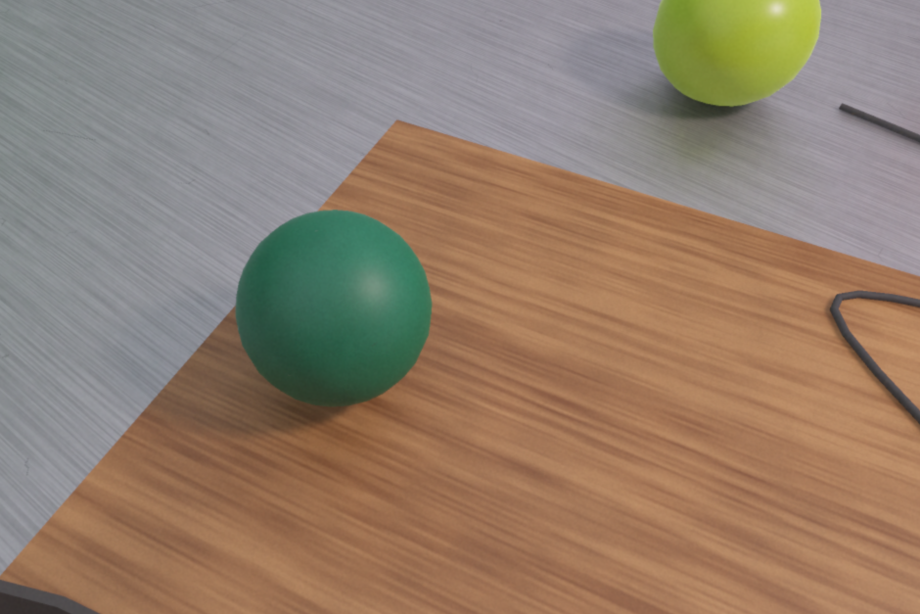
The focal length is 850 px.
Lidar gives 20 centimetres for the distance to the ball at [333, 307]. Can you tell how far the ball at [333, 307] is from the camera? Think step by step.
Distance from the camera ≈ 20.0 cm, as given
There's nothing to calculate: the depth is 20.0 cm.
